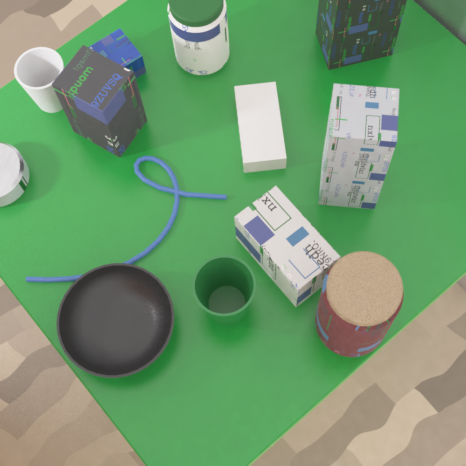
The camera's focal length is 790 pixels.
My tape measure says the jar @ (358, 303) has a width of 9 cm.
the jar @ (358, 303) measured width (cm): 9
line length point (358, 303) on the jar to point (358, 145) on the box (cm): 19
